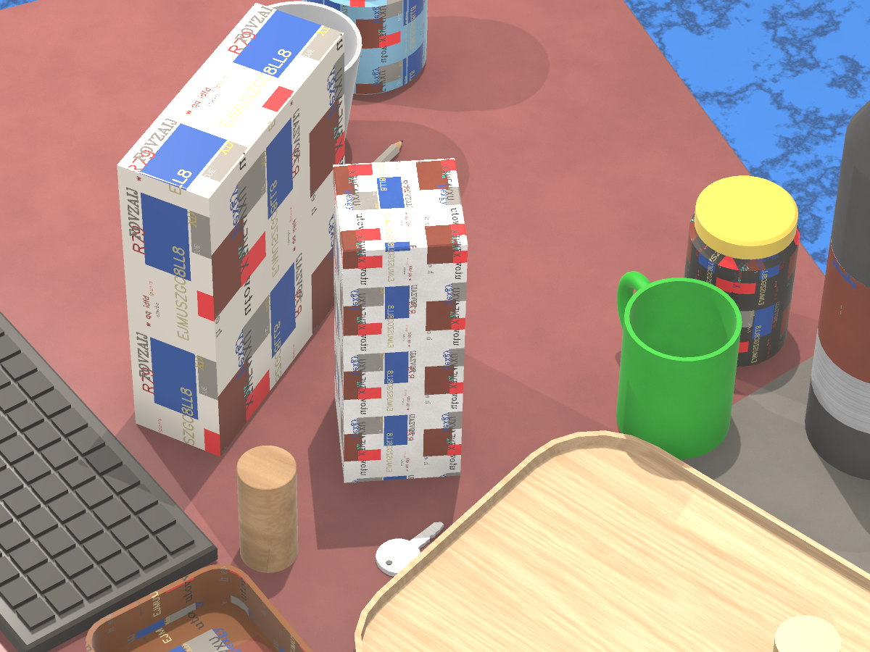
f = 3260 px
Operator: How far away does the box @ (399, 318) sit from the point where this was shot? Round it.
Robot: ~1.8 m.
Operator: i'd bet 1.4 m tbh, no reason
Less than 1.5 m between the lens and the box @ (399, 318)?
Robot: No.
